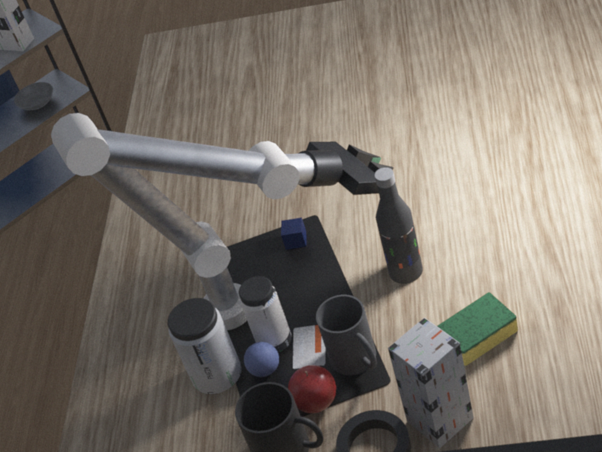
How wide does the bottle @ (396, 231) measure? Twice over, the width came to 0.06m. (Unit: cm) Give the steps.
True span = 6.0 cm (your figure)
No estimate is needed, so the answer is 6.0 cm.
